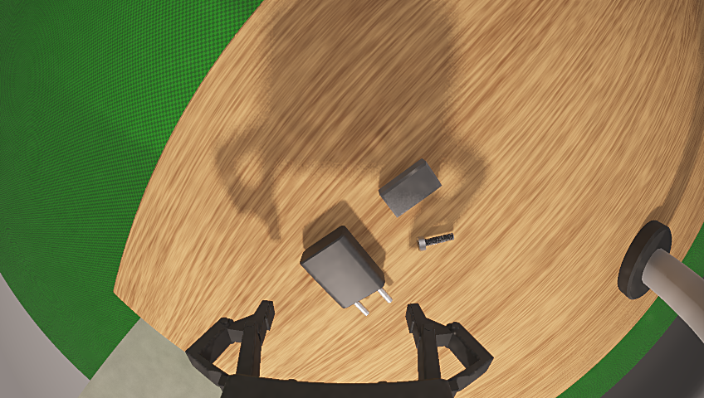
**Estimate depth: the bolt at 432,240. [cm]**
about 16.7 centimeters

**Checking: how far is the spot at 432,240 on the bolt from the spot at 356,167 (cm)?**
about 6.5 centimeters

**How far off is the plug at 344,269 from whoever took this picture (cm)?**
about 16 centimeters

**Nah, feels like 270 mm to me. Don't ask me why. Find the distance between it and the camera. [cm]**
about 16 centimeters

